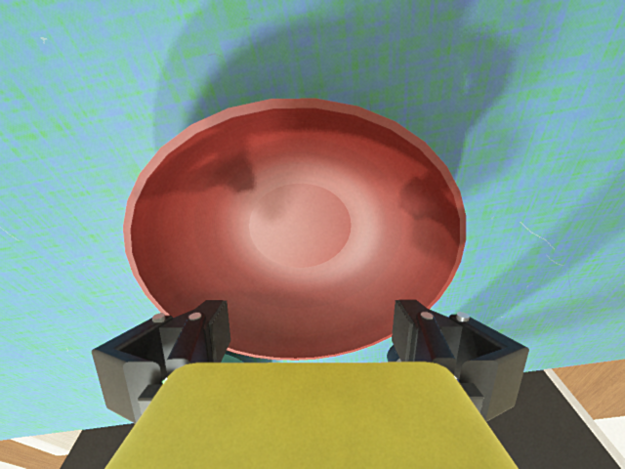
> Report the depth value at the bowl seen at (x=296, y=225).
170 millimeters
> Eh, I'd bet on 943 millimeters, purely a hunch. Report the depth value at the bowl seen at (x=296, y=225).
170 millimeters
